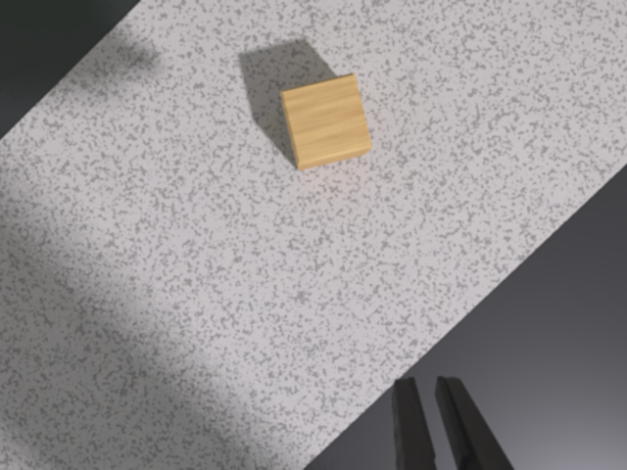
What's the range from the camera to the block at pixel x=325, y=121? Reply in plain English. Estimated at 24.5 centimetres.
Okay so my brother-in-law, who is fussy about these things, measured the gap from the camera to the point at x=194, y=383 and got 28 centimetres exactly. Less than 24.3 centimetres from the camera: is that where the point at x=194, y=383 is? No
